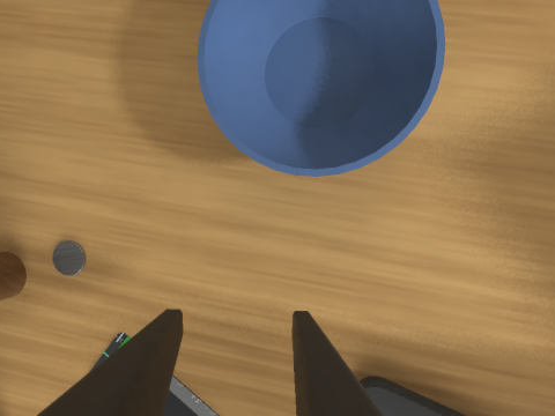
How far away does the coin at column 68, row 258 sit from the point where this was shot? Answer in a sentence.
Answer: The distance from the camera to the coin at column 68, row 258 is 21 centimetres.
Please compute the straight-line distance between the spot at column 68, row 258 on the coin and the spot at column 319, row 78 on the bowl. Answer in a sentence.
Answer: In the real scene, the spot at column 68, row 258 on the coin and the spot at column 319, row 78 on the bowl are separated by 15.9 centimetres, point to point.
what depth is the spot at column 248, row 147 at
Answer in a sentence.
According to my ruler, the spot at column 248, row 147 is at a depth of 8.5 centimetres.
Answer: The spot at column 248, row 147 is at a depth of 8.5 centimetres.
